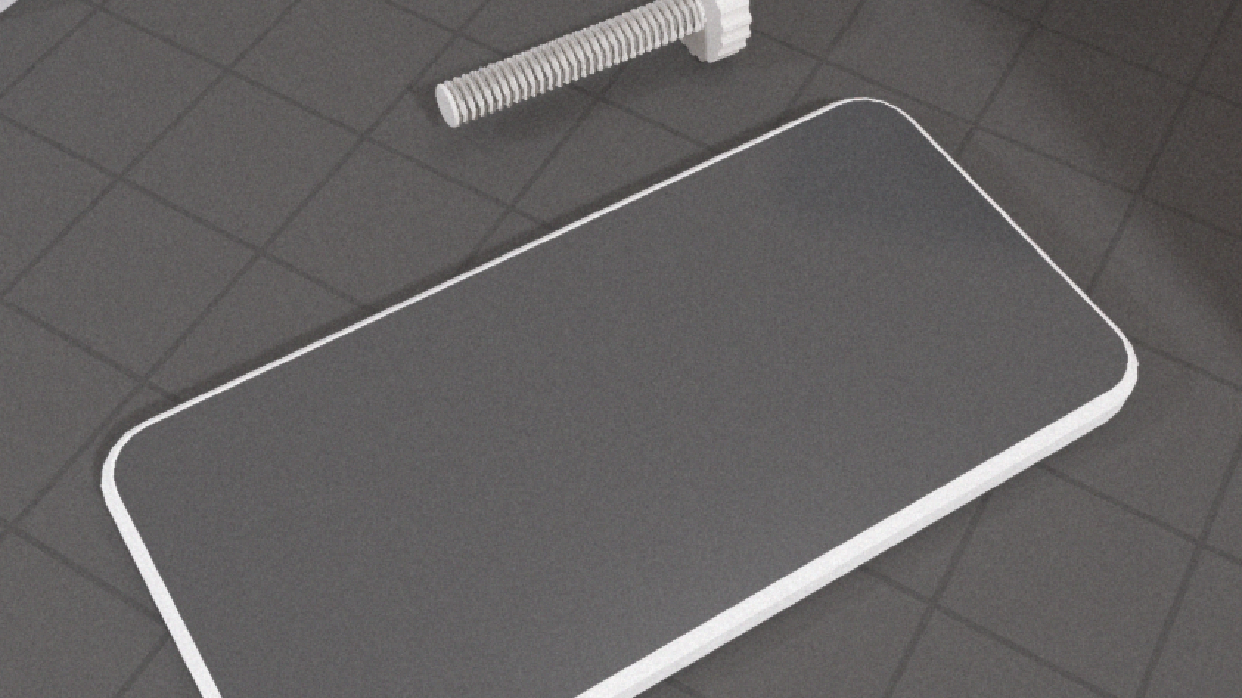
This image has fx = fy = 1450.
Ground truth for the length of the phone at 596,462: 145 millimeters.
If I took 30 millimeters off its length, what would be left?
115 millimeters
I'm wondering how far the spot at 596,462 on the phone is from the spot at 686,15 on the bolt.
about 90 millimeters
